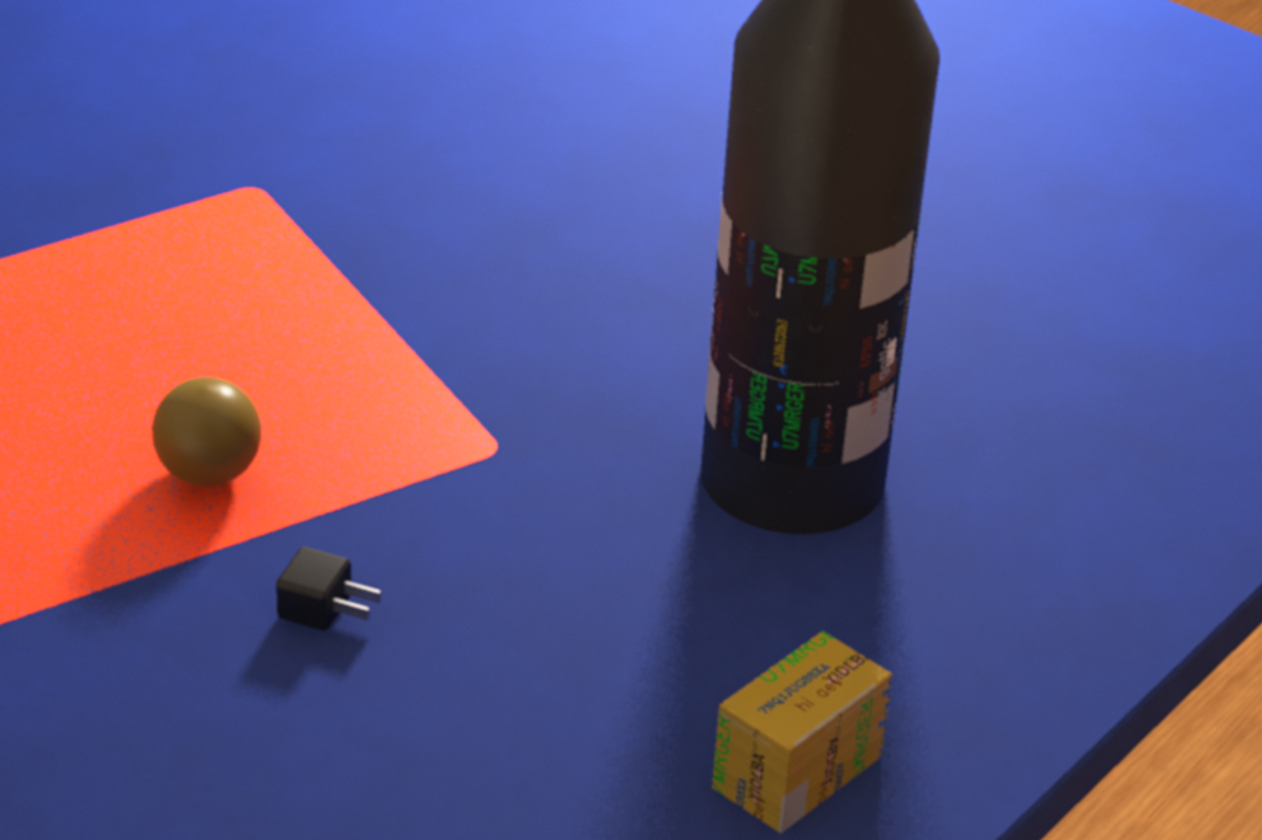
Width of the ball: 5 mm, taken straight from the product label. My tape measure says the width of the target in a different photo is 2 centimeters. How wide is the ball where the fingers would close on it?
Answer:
That 5 mm doesn't fit this picture. I'd estimate 5 centimeters.
